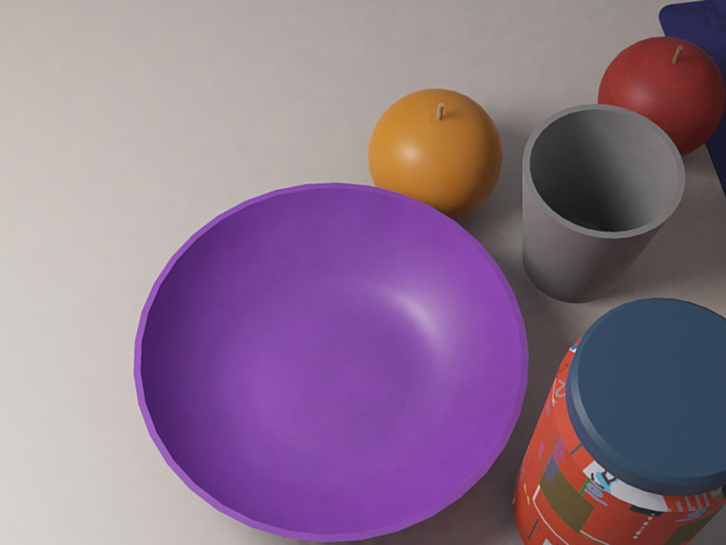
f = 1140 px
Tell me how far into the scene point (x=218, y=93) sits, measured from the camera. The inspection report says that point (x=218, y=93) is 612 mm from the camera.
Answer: That's 612 mm.
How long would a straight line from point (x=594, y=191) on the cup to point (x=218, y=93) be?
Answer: Straight line: 207 mm.
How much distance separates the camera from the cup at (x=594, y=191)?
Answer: Depth: 553 mm.
